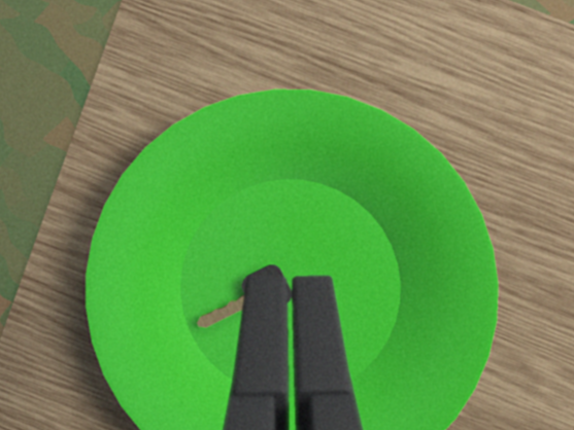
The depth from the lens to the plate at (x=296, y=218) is 19.7cm.
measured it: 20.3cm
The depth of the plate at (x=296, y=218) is 20.3cm.
